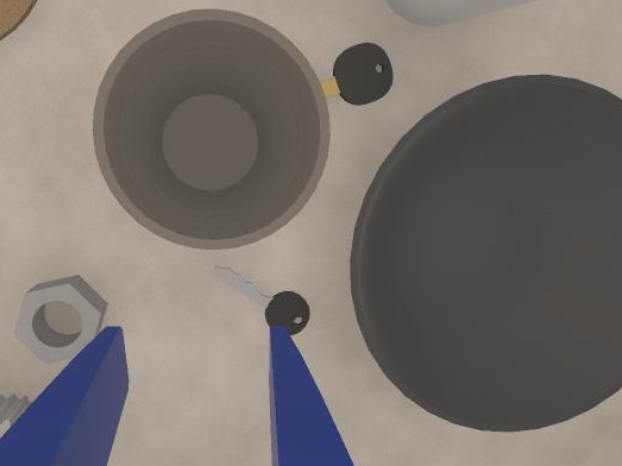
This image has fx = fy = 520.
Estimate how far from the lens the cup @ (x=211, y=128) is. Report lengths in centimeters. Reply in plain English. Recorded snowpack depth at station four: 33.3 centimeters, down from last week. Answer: It's about 22.5 centimeters away.
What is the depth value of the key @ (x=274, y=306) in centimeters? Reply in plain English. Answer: Looks like 24.3 centimeters.
